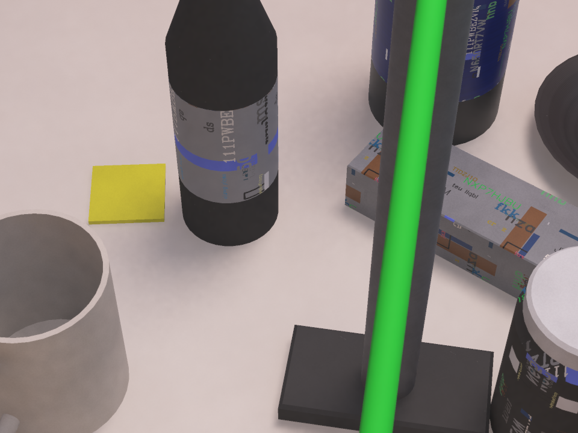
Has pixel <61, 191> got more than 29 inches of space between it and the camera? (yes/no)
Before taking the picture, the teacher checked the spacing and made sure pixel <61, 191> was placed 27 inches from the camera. No
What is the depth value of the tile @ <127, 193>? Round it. Around 27 inches
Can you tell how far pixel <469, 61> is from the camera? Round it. Around 26 inches
